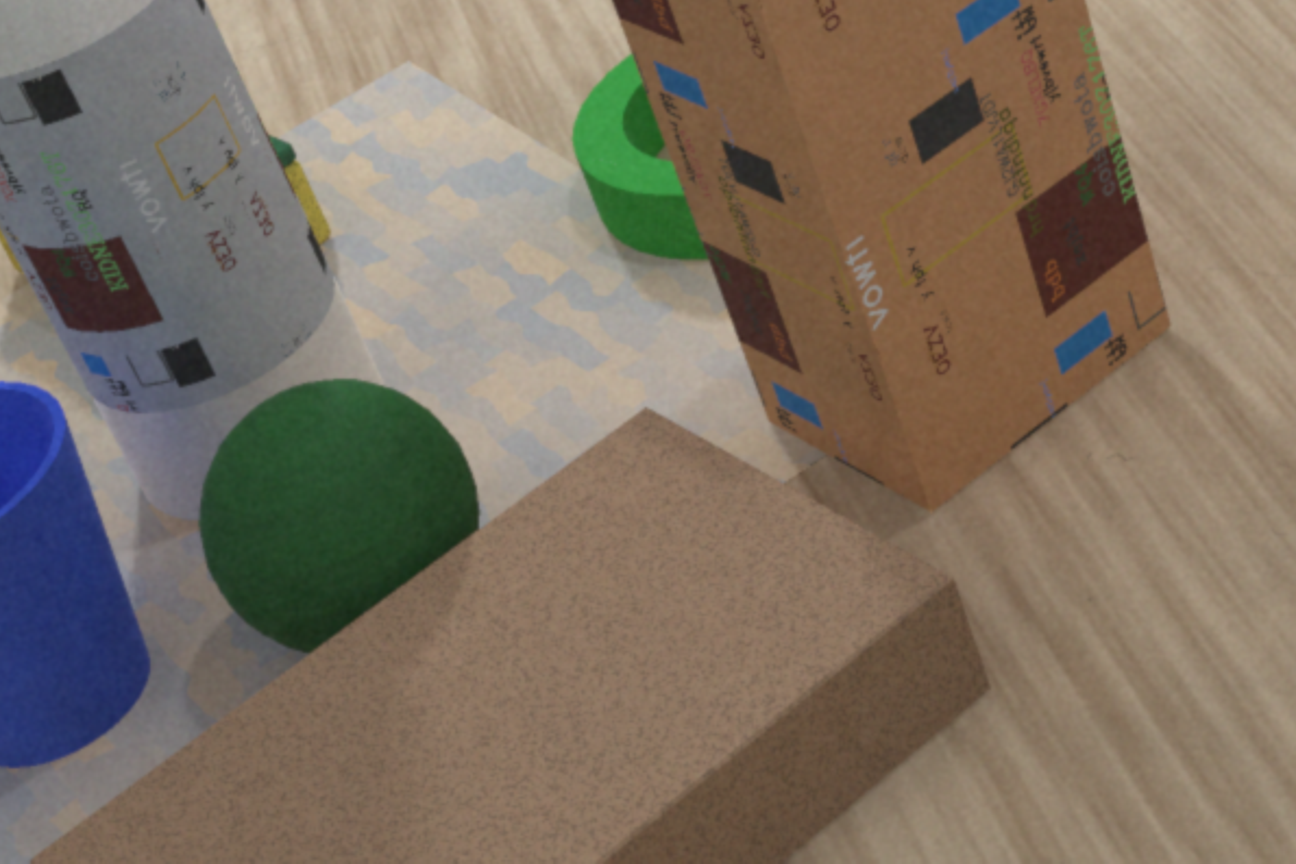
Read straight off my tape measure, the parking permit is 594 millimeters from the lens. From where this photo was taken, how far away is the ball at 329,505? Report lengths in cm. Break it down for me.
Real size ≈ 6.8 cm
Edges: (214, 580), (435, 418)
Size in pixels = √((435 - 214)² + (580 - 418)²) = 274 px
Focal length ≈ 2880 px
Distance = focal length · real size / size in pixels = 2880 · 6.8 / 274 = 71.5 cm
